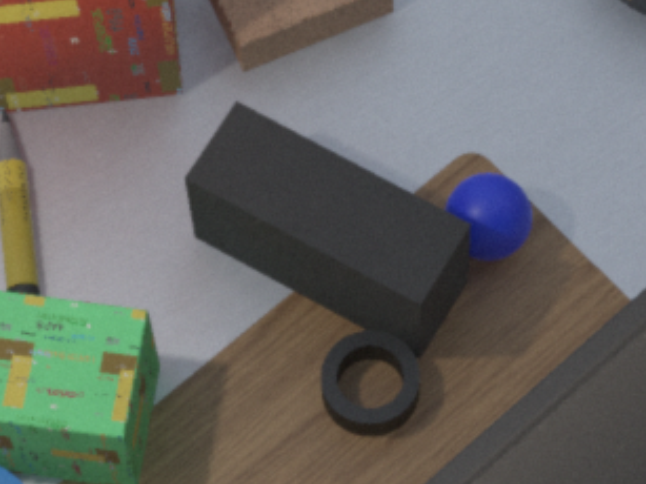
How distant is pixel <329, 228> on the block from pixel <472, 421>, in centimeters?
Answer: roughly 12 cm
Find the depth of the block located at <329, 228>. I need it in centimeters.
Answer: roughly 136 cm
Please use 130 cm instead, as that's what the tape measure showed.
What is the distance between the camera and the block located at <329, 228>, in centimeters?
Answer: 130 cm
